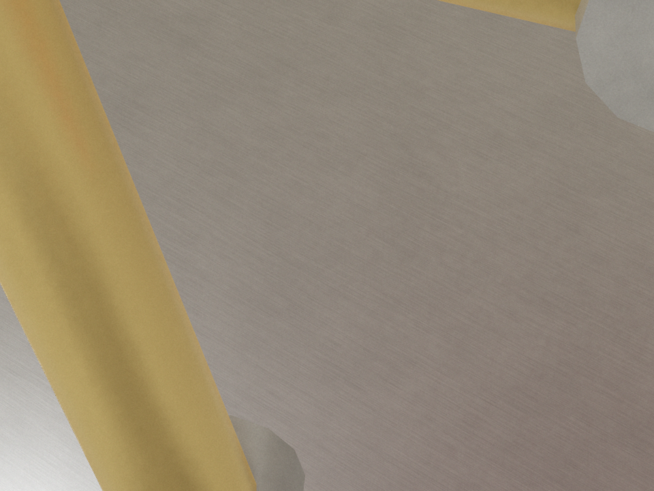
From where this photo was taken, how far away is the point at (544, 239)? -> 1.41 m
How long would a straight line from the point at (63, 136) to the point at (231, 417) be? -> 0.3 m
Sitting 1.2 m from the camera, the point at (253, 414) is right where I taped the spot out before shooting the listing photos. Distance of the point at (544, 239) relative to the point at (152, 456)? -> 0.5 m
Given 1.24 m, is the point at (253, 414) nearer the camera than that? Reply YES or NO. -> YES
